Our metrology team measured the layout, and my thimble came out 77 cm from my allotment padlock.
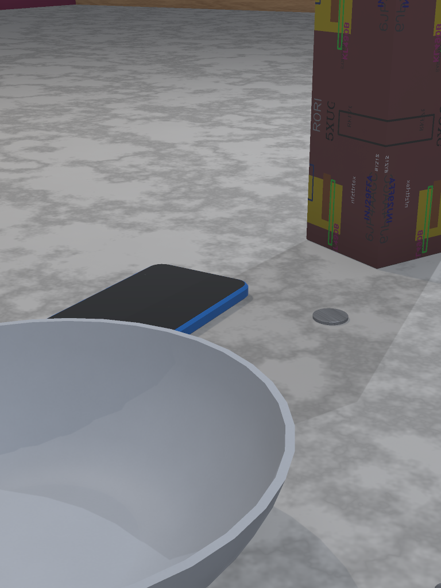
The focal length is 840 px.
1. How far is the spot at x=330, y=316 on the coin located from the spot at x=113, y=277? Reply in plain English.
~14.7 cm
